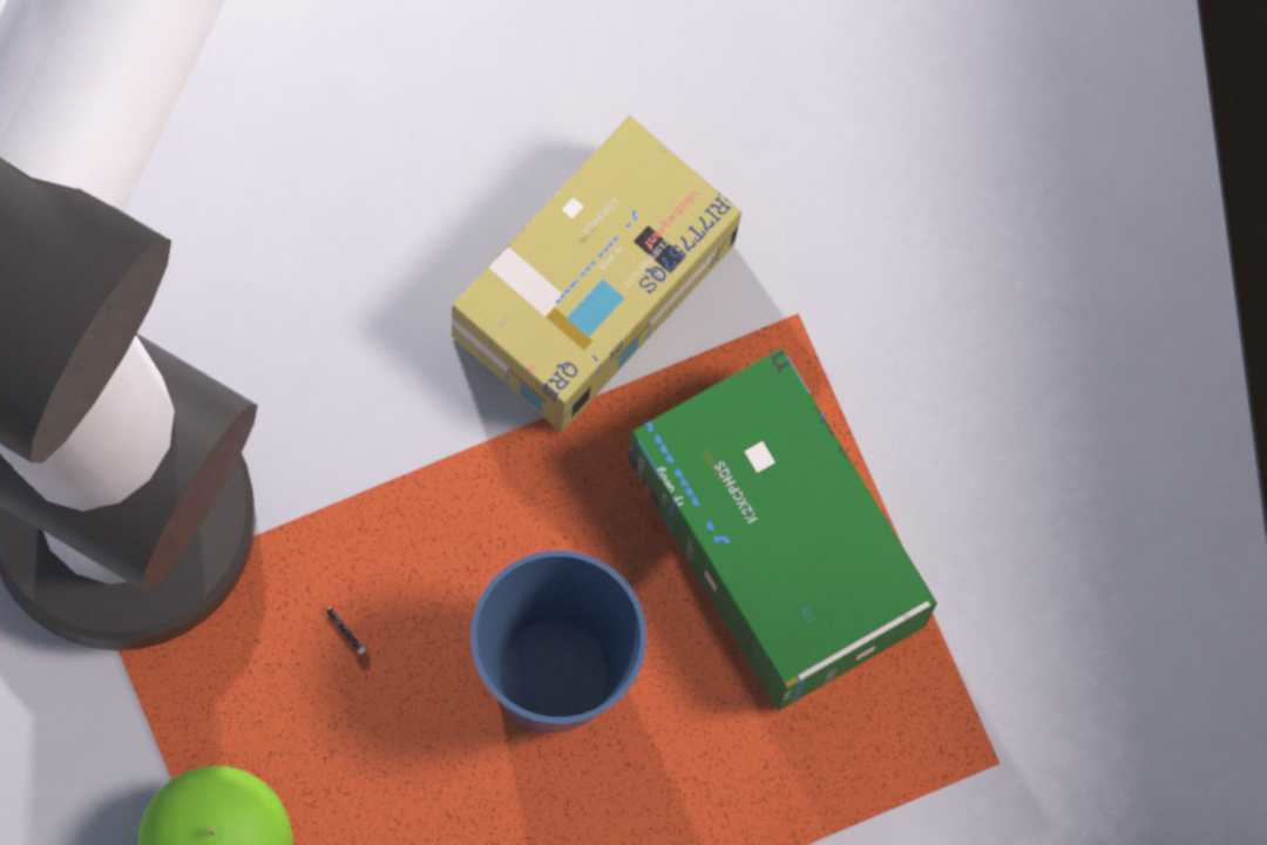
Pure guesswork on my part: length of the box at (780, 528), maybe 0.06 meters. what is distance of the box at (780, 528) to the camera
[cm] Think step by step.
Real size: about 15.9 cm
Edges: (700, 393), (861, 663)
Size in pixels = sqrt((861 - 700)^2 + (663 - 393)^2) = 314 px
Focal length: about 5290 px
Depth = focal length * real size / size in pixels = 5290 * 15.9 / 314 = 267.9 cm
